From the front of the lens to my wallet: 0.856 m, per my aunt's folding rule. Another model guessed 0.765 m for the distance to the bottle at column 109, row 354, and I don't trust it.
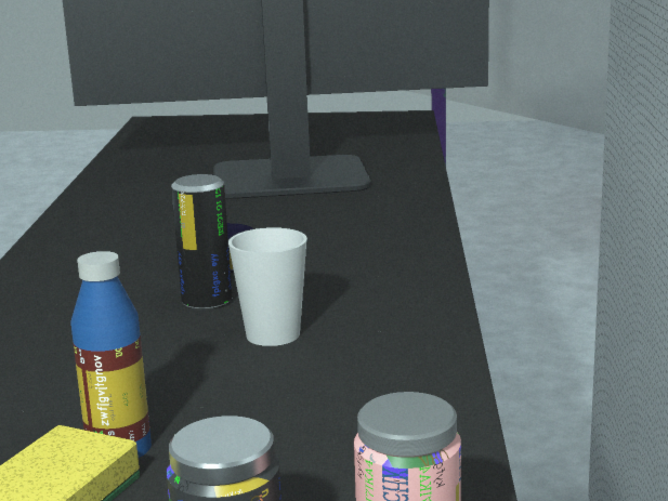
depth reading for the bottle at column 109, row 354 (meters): 0.857
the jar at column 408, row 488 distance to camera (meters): 0.69
